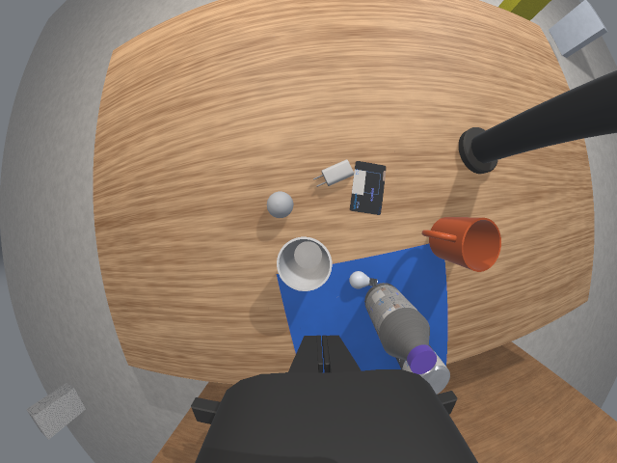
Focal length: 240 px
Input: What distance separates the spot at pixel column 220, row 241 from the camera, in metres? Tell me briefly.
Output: I'd estimate 0.412 metres.
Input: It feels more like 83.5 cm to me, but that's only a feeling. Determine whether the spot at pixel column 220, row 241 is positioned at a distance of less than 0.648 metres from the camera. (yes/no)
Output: Yes.
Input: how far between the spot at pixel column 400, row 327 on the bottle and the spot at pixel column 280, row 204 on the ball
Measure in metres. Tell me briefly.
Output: My estimate is 0.239 metres.
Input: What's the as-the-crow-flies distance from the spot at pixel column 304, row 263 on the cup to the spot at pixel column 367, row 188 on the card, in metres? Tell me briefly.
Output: ~0.165 metres
